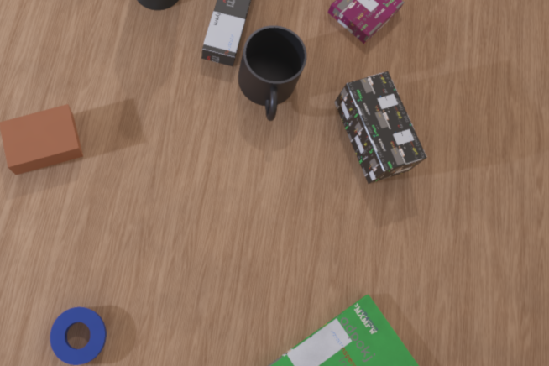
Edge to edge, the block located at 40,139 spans 9.8 cm.
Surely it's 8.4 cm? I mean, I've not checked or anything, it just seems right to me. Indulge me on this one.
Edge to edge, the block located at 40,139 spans 9.8 cm.
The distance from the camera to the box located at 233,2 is 94.1 cm.
